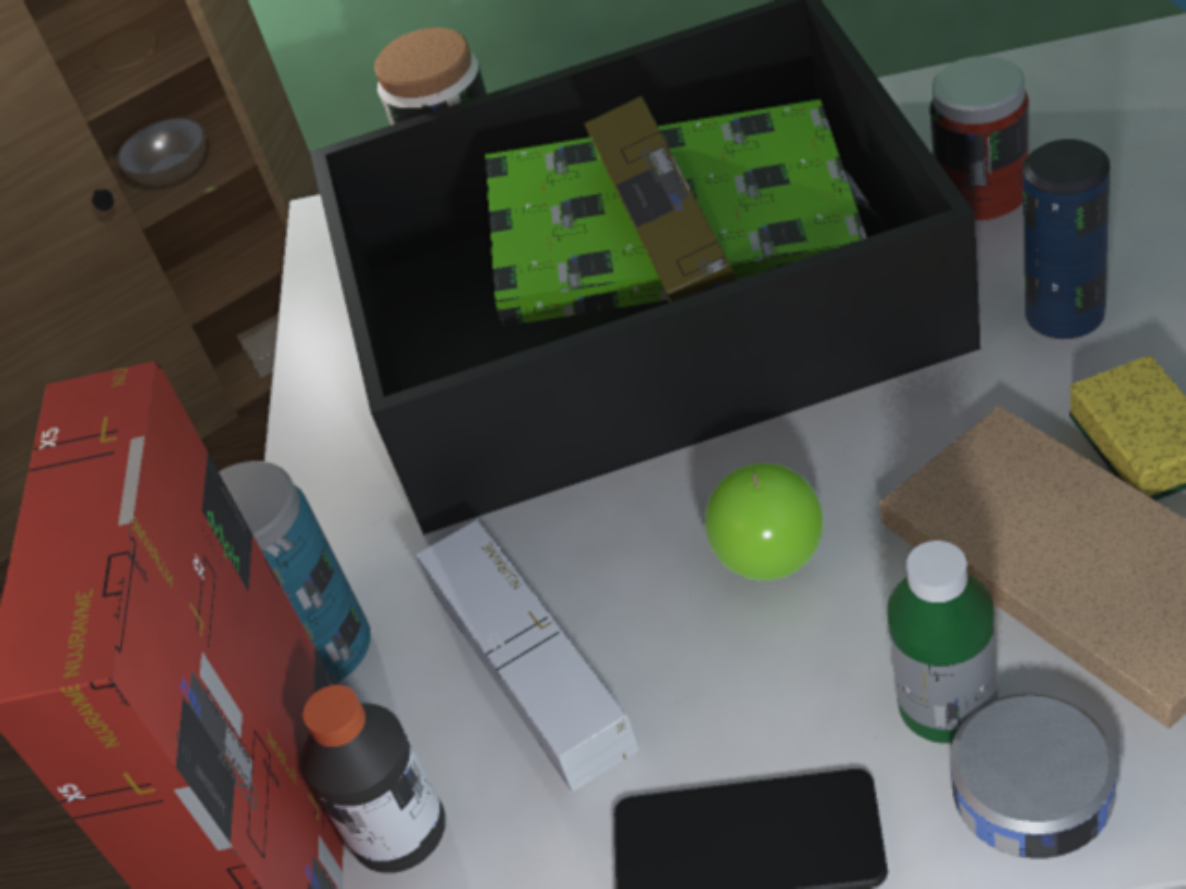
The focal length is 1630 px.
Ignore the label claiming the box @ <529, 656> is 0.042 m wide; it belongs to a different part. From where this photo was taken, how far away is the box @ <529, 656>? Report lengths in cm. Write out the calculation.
Physical size ≈ 4.8 cm
Opposite edges: (493, 676), (560, 629)
Size in the image = √((560 − 493)² + (676 − 629)²) = 82 px
Depth = focal length × physical size / size in the image = 1630 × 4.8 / 82 = 95.4 cm
